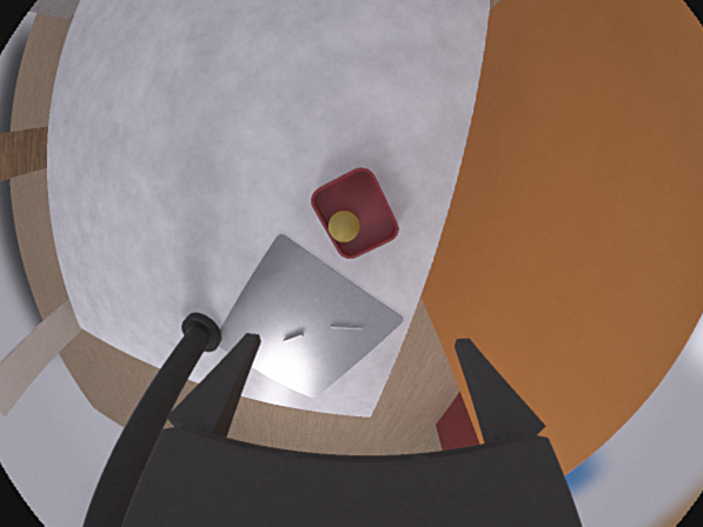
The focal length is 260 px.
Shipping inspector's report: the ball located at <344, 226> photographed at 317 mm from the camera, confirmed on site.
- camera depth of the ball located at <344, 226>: 317 mm
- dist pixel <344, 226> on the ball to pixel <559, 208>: 465 mm
